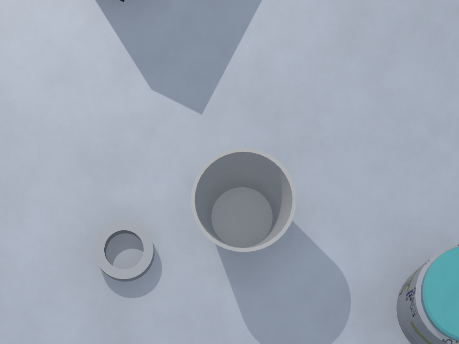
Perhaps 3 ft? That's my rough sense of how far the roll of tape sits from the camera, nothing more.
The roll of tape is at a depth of 4 ft.
